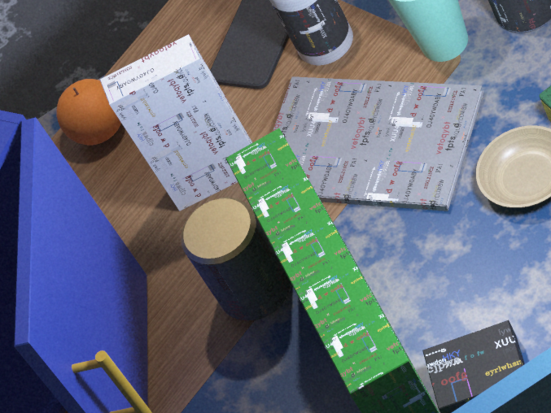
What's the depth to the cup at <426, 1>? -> Somewhere near 2.3 metres.
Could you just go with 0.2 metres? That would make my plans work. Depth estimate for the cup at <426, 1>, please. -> 2.3 metres from the camera.
